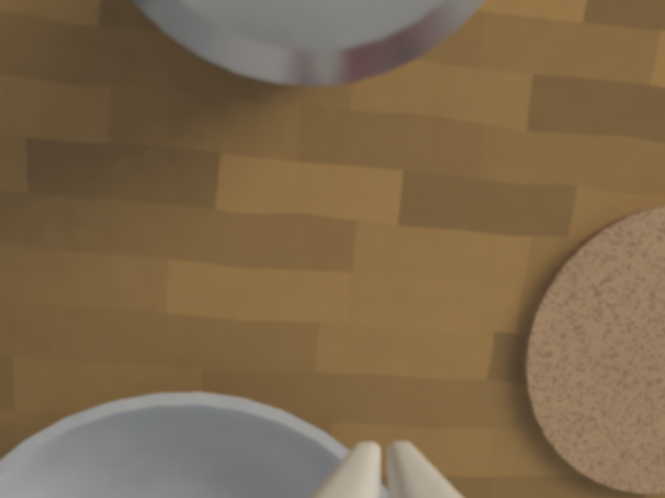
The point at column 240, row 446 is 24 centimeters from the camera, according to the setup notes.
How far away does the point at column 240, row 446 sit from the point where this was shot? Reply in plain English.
No need to estimate: it's 24 centimeters.
